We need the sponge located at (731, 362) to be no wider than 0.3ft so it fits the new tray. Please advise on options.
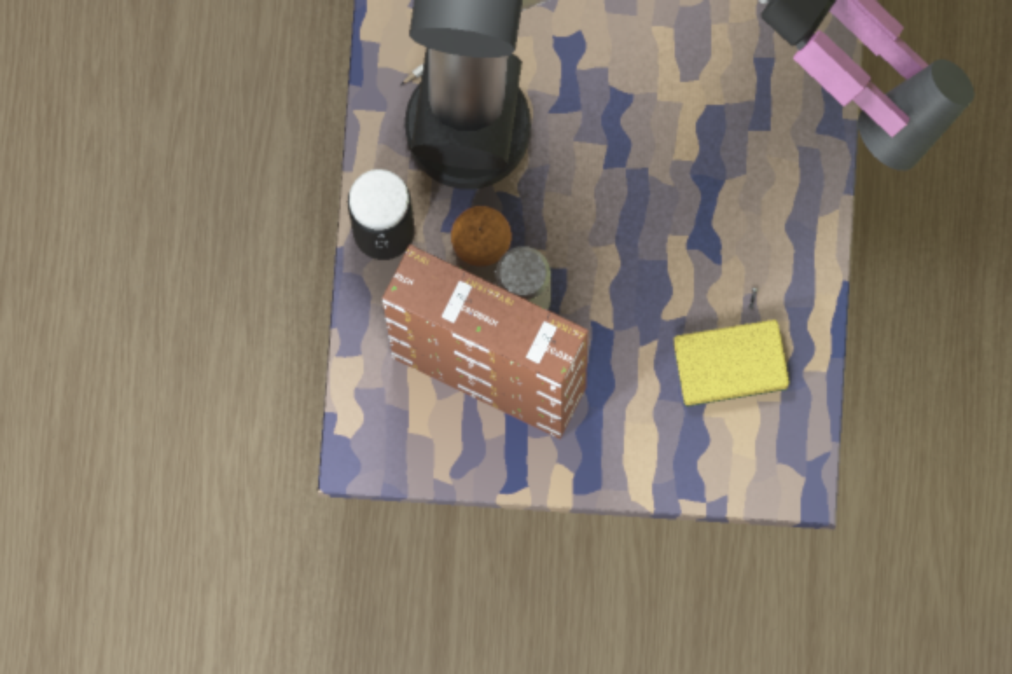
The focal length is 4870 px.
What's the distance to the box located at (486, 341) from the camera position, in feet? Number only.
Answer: 14.9
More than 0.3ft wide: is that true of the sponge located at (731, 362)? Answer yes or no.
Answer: no
